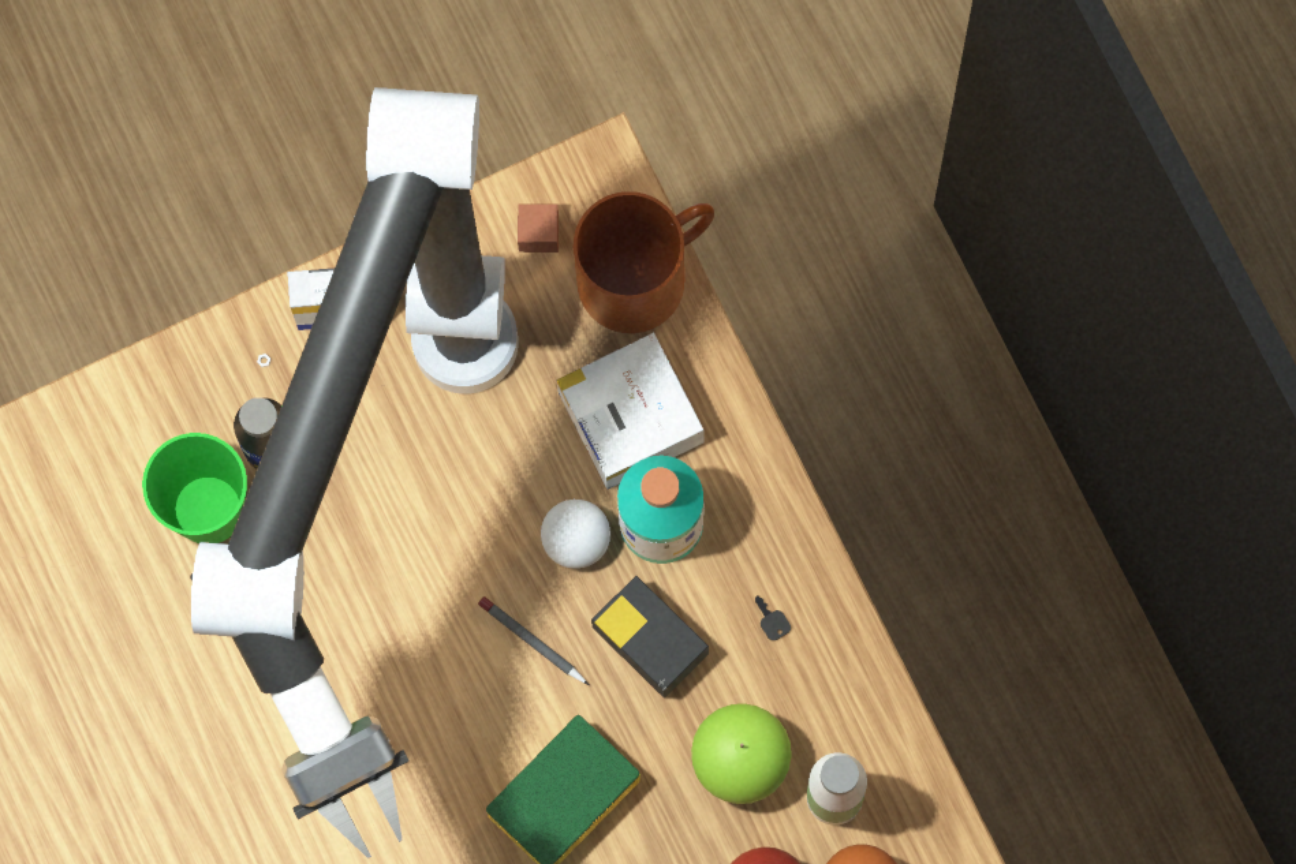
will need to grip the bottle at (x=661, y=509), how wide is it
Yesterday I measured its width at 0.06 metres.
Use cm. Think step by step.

True size ≈ 6.0 cm, as given
Answer: 6.0 cm
